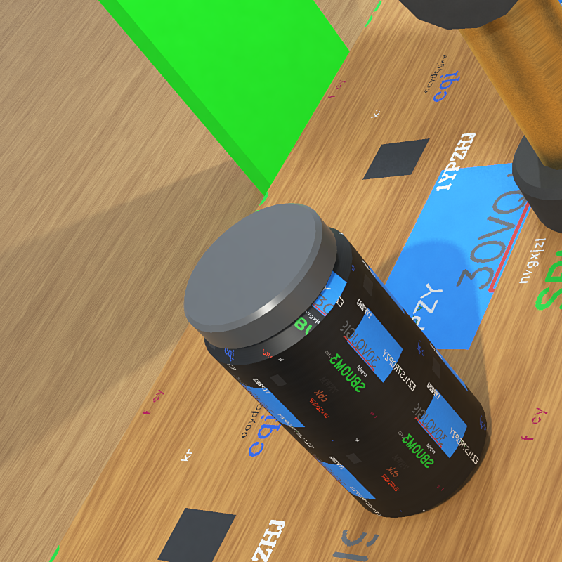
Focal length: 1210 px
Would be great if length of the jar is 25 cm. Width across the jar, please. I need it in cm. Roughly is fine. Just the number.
7

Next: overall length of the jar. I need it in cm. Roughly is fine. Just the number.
16

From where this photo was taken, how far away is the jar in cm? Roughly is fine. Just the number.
49

